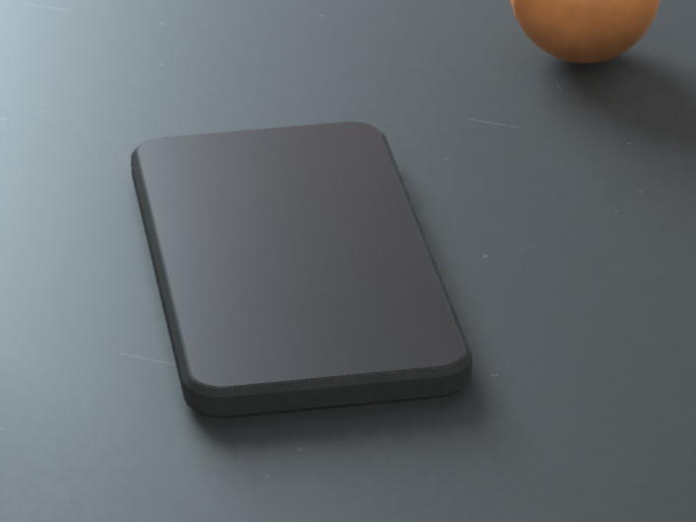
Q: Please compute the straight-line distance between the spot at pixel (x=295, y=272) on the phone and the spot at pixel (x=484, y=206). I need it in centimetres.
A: 7 centimeters.
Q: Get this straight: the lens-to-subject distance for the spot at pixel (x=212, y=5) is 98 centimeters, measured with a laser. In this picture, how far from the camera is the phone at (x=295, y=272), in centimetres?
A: 81 centimeters.
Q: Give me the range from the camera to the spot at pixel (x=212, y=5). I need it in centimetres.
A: 98 centimeters.
